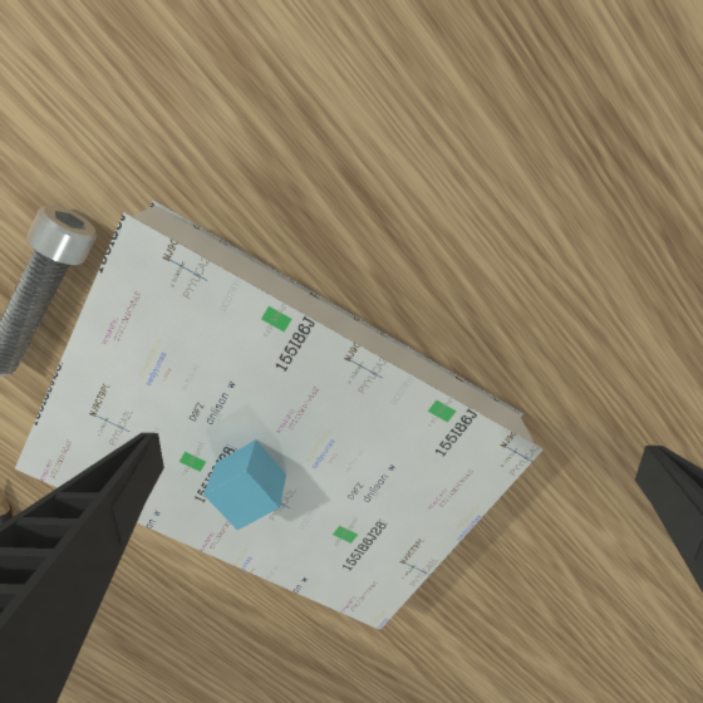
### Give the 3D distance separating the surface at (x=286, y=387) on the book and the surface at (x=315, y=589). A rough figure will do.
13 centimeters

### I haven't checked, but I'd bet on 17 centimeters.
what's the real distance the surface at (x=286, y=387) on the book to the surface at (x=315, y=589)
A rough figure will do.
13 centimeters

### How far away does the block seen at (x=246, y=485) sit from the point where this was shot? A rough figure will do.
24 centimeters

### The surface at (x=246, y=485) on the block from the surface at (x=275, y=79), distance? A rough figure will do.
18 centimeters

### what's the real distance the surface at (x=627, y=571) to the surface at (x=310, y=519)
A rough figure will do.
21 centimeters

